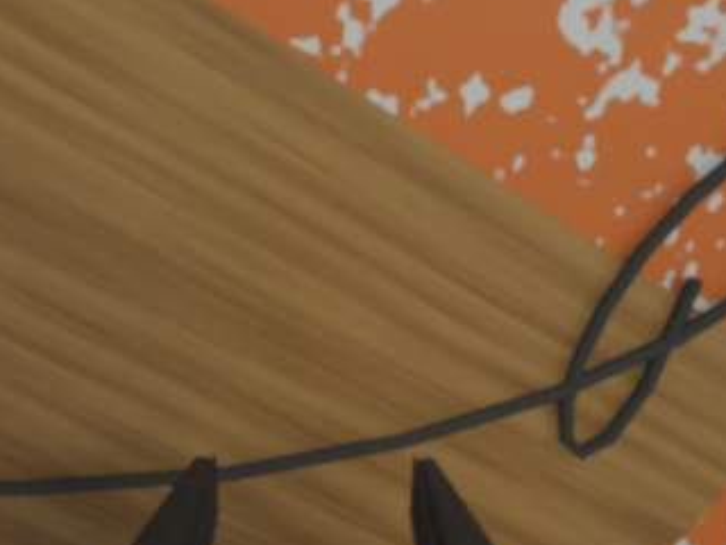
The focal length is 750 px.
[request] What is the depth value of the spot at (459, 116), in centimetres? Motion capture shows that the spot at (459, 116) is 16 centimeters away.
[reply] 16
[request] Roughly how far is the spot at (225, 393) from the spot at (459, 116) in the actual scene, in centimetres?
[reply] 8.3
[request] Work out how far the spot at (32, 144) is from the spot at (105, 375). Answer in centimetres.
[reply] 5.5
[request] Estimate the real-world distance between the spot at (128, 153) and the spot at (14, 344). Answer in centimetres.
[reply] 5.3
